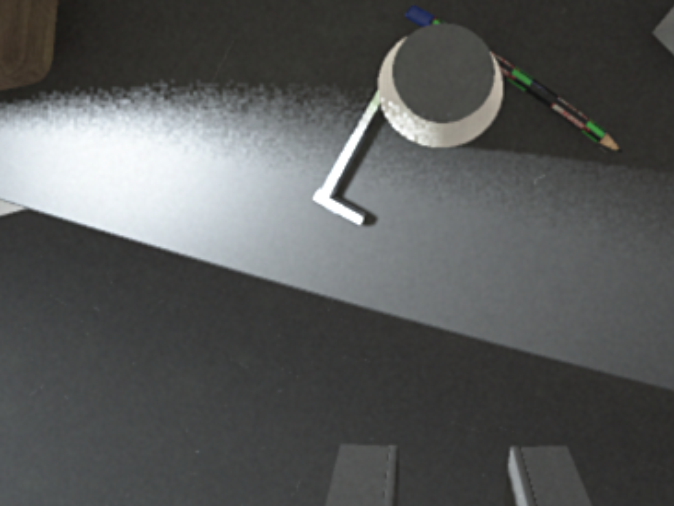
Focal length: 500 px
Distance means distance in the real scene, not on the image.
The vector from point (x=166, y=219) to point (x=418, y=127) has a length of 19.7 cm.
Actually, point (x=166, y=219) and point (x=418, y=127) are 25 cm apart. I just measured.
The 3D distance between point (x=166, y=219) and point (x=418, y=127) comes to 25 cm.
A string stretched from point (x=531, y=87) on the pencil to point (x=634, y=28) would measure 9.8 cm.
